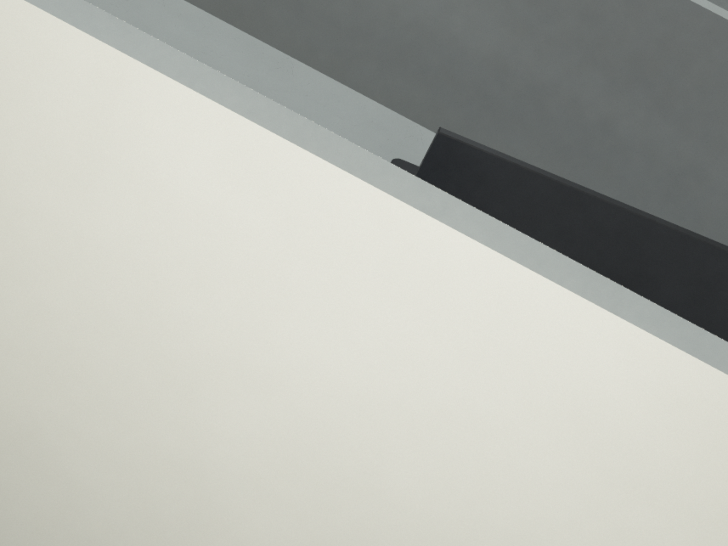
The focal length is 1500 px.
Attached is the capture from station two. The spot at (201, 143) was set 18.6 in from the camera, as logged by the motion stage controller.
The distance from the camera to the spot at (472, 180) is 39.4 in.
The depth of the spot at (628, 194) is 54.2 in.
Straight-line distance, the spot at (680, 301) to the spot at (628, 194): 13.9 in.
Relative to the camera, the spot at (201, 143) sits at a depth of 18.6 in.
